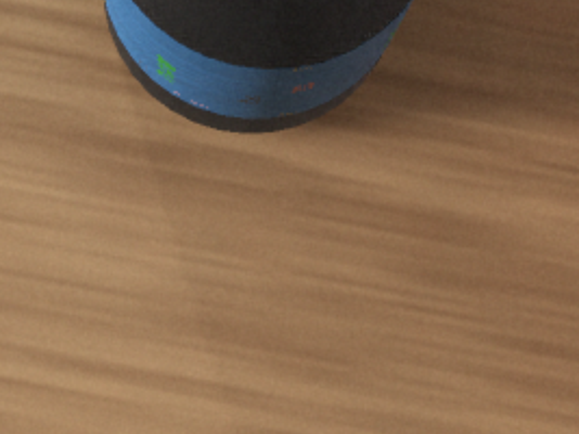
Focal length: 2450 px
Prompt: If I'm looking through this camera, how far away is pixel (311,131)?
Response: 37.3 centimeters.

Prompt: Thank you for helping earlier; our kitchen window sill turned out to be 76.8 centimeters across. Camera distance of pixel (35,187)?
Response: 37 centimeters.

